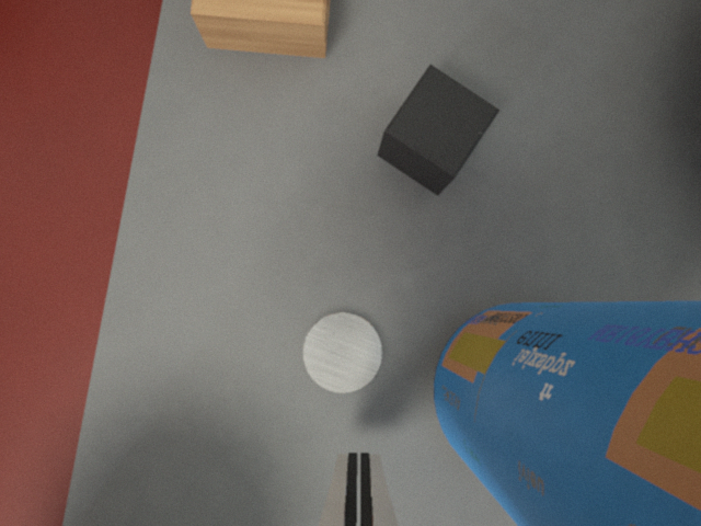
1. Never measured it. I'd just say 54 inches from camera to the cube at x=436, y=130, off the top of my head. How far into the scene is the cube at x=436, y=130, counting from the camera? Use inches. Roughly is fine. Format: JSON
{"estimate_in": 5}
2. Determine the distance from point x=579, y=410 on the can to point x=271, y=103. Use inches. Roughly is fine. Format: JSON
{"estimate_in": 5}
